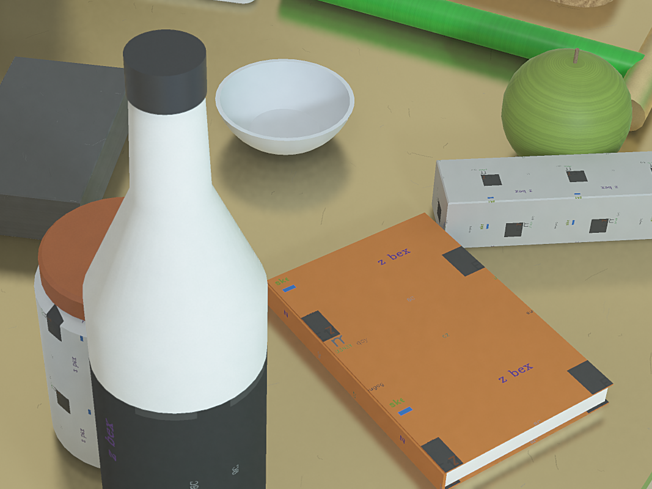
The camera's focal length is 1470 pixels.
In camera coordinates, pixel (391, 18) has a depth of 109.1 cm.
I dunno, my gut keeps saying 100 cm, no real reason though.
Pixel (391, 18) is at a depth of 109.1 cm.
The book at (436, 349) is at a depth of 82.3 cm.
